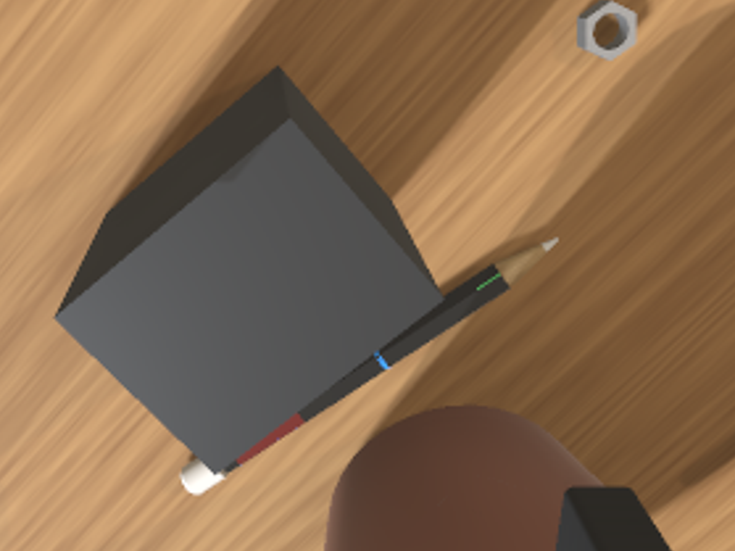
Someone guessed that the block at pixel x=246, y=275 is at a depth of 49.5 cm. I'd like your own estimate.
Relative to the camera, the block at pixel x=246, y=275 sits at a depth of 13.4 cm.
